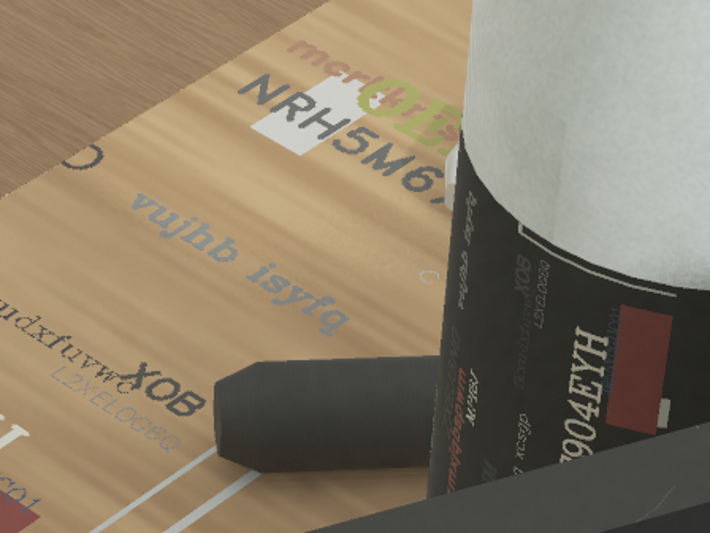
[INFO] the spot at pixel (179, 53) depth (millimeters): 2186
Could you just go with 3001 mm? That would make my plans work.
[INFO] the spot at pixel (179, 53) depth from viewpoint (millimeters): 2186
